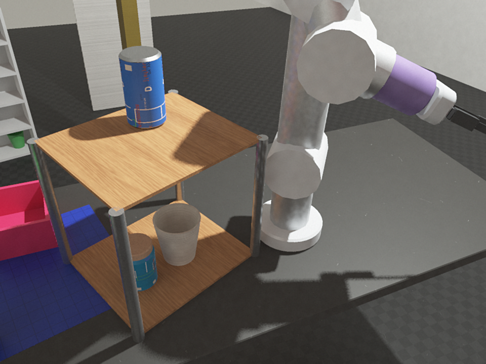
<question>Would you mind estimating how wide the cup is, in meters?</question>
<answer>0.078</answer>
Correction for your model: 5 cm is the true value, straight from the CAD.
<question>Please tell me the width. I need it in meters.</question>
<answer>0.05</answer>
